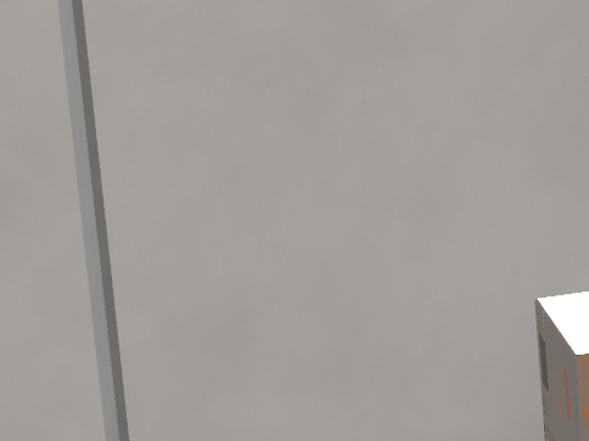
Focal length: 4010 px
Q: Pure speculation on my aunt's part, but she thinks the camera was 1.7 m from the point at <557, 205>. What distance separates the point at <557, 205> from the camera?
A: 1.56 m, roughly.
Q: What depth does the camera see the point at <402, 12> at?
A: Depth: 1.51 m.
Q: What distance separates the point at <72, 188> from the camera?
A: 1.46 m from the camera.
